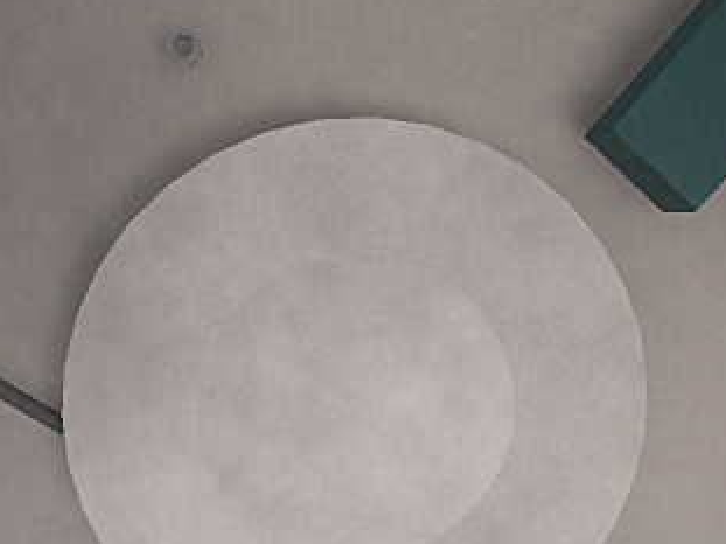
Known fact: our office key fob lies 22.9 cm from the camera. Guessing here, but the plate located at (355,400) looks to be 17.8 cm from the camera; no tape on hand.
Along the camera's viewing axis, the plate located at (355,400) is 23 cm out.
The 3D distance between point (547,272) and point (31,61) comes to 17.4 cm.
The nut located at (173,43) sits 21.7 cm from the camera.
